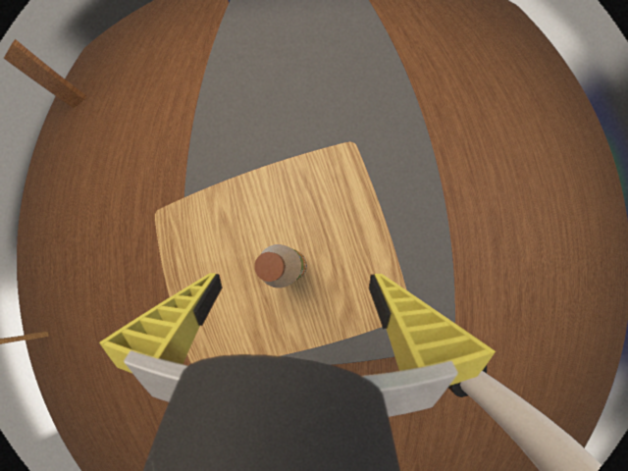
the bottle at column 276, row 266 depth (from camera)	22 centimeters
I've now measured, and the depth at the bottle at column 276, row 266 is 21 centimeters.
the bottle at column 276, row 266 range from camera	21 centimeters
